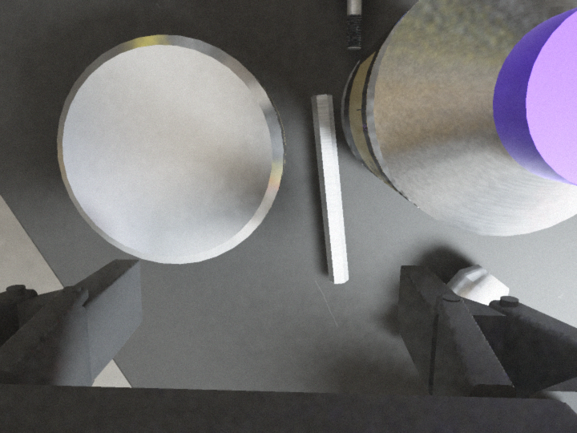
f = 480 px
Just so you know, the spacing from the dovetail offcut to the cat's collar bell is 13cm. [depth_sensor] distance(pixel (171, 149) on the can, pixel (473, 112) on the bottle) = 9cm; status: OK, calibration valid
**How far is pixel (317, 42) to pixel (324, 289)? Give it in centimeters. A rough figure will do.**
9

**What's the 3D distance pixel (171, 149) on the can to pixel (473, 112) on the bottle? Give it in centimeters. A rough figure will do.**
9

